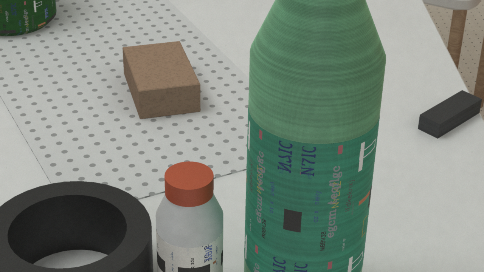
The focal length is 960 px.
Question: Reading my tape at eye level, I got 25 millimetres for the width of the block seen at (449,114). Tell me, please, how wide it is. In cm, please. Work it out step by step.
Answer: True size = 2.5 cm (your figure)
Answer: 2.5 cm
